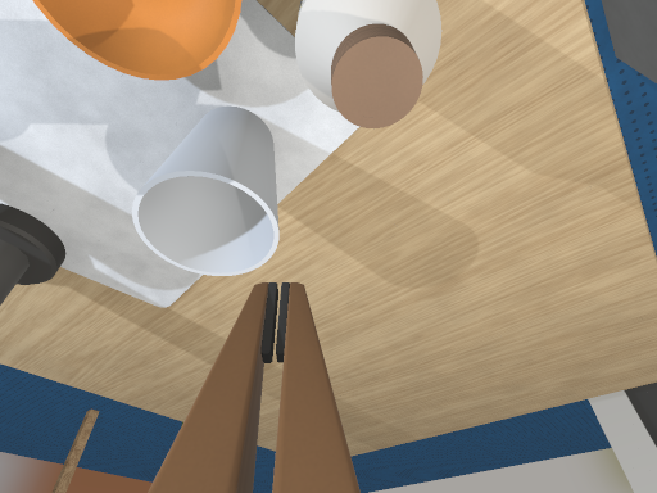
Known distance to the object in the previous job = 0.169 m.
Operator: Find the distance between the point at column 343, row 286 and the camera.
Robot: 0.397 m
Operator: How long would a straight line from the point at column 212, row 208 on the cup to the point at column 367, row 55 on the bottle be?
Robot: 0.175 m
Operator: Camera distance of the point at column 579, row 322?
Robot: 0.451 m
